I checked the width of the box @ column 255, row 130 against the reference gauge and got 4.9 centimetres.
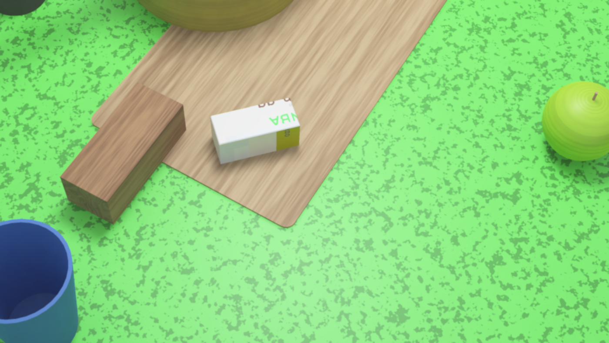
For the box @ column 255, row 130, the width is 4.9 centimetres.
